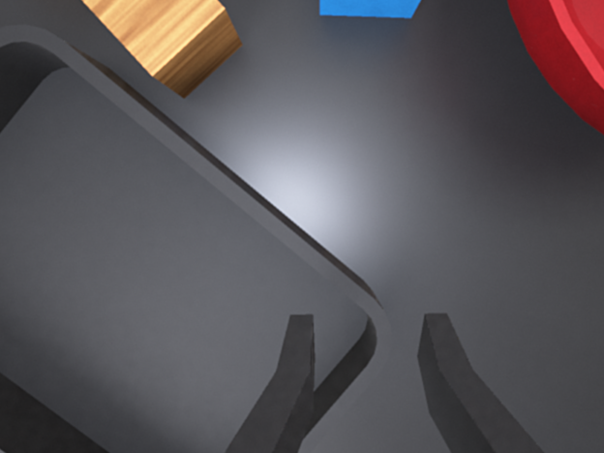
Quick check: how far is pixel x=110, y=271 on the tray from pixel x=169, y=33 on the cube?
3.6 inches

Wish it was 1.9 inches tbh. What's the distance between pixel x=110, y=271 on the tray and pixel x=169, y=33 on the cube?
3.6 inches

